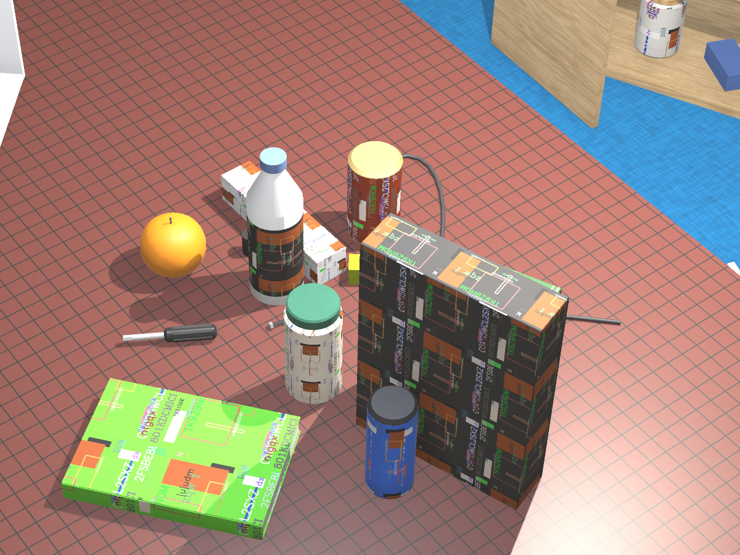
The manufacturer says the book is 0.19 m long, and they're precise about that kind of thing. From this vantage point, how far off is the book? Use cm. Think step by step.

Real size = 19.0 cm (your figure)
Endpoints: (83, 435), (283, 479)
Size in the image = √((283 - 83)² + (479 - 435)²) = 205 px
Focal length ≈ 1680 px
Depth = focal length × real size / size in the image = 1680 × 19.0 / 205 = 155.7 cm
